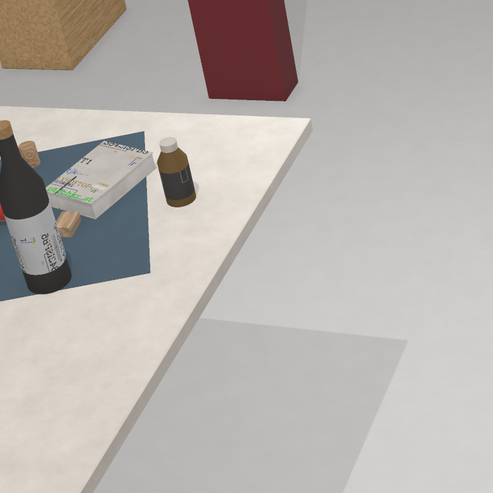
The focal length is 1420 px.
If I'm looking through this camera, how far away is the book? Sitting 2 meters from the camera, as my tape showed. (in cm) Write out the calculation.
Depth: about 200.0 cm, as given
No estimate is needed, so the answer is 200.0 cm.
